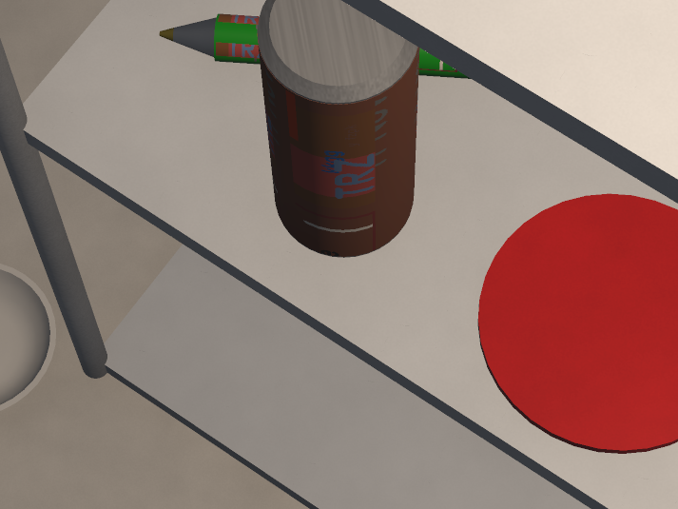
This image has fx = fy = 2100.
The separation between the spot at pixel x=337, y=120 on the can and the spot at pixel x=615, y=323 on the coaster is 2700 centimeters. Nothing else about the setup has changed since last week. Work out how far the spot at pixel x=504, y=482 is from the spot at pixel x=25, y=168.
31.6 centimeters
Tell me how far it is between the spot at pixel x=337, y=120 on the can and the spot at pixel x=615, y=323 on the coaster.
About 15.5 centimeters, going by the photo. Is 2700 centimeters a typo?
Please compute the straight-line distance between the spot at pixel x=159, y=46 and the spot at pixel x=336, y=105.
17.4 centimeters
